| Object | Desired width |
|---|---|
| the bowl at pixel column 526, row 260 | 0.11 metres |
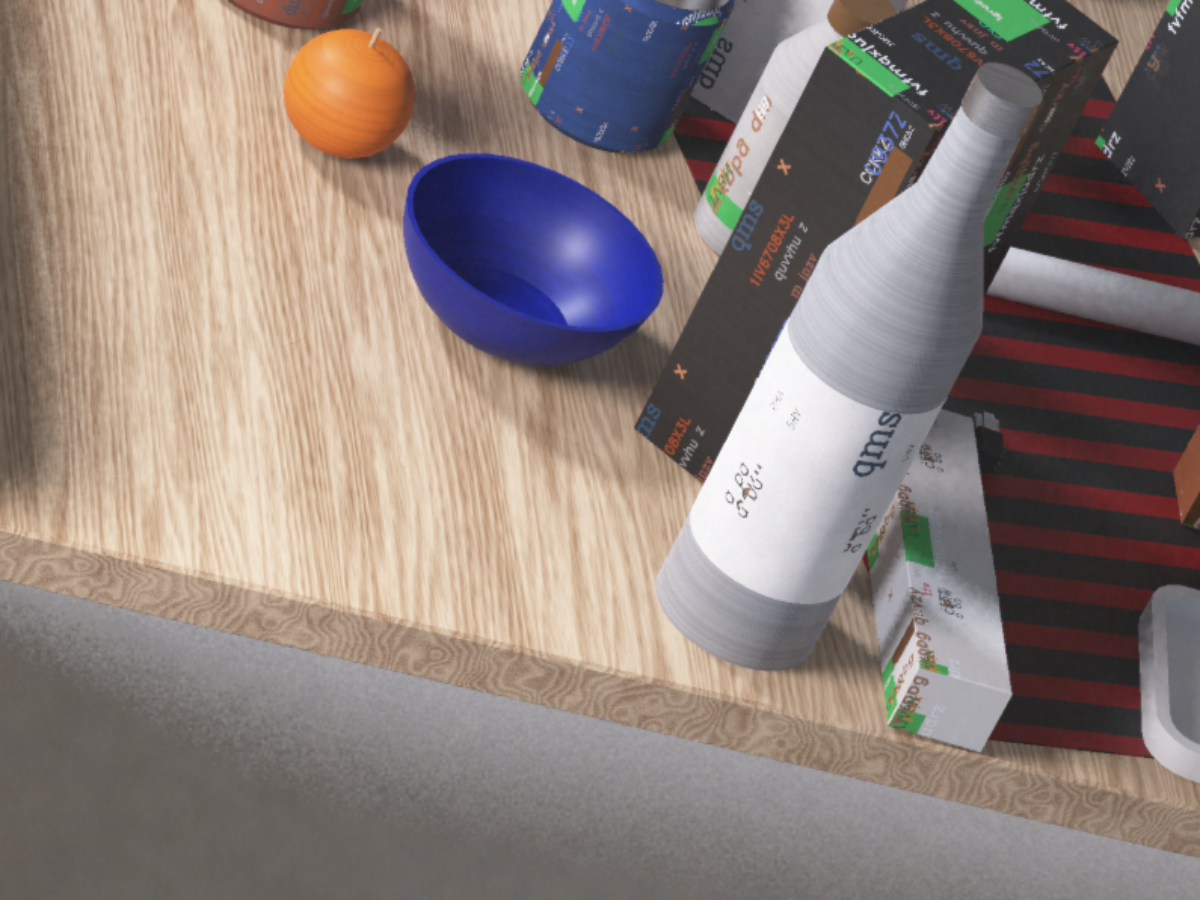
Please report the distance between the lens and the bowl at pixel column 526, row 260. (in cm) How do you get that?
Physical size ≈ 12.1 cm
Opposite edges: (405, 204), (642, 323)
Apparent size = √((642 − 405)² + (323 − 204)²) = 265 px
Focal length ≈ 7290 px
Depth = focal length × physical size ÷ apparent size = 7290 × 12.1 ÷ 265 = 332.9 cm
